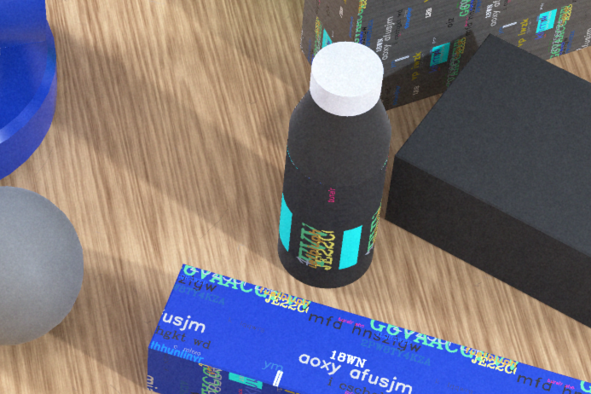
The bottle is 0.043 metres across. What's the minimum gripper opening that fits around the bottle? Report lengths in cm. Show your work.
Real size ~ 4.3 cm (from the question)
Answer: 4.3 cm
